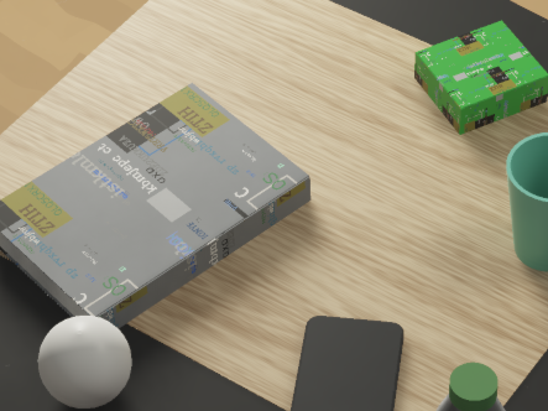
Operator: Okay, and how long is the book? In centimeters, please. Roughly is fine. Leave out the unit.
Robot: 21
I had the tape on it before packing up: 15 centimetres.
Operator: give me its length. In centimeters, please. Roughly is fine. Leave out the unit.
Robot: 15
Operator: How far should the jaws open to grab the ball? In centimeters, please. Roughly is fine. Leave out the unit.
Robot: 5
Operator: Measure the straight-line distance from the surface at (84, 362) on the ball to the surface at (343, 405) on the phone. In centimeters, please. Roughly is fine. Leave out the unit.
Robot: 13
